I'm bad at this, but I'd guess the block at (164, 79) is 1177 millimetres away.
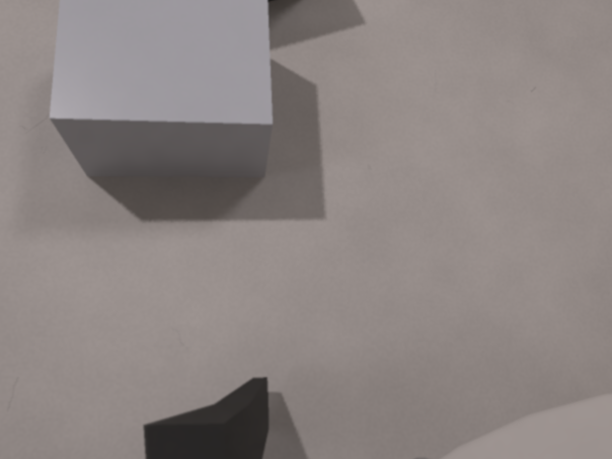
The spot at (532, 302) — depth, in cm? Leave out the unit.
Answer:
14.6
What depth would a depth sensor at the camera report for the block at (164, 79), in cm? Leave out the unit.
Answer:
11.9
